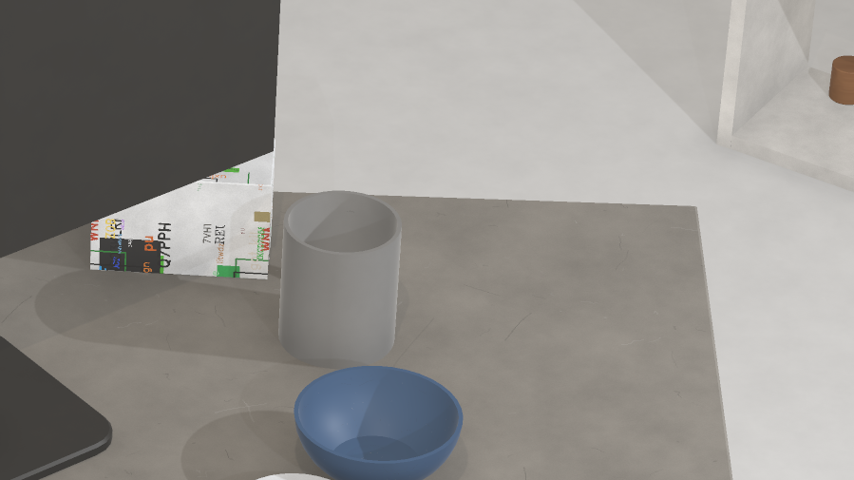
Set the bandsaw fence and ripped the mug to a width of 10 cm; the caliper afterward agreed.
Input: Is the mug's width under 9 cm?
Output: Nope.
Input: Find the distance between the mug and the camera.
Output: 404 cm.
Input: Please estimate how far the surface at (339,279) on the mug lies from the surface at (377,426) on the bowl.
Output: 13 cm.
